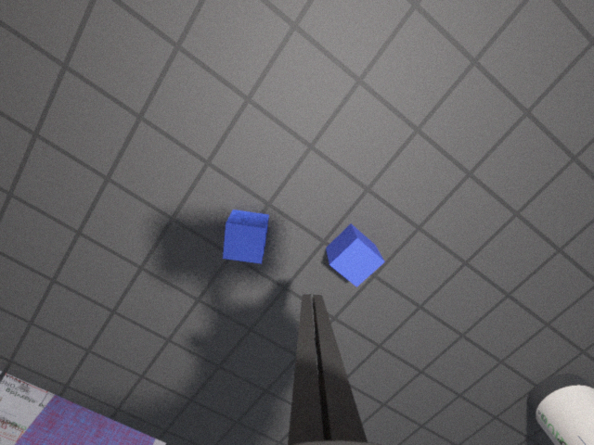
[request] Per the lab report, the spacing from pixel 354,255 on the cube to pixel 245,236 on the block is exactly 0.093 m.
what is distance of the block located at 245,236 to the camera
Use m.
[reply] 0.266 m
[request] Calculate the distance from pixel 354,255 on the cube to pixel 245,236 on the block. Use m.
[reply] 0.093 m
